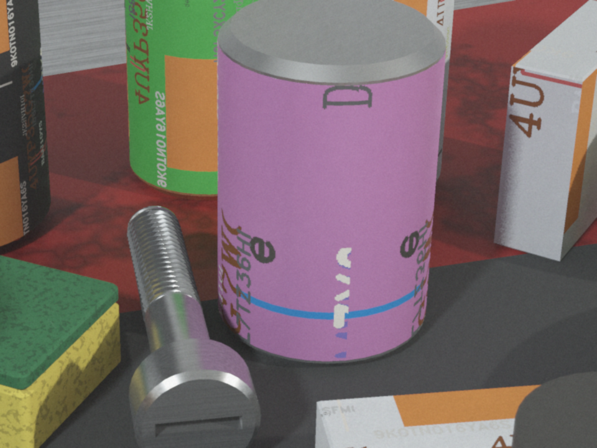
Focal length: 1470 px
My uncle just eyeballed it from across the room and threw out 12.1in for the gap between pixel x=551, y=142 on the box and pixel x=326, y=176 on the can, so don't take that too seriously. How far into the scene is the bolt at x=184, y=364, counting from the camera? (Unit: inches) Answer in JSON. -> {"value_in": 17}
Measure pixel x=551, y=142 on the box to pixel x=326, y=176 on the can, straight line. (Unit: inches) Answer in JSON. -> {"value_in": 4.8}
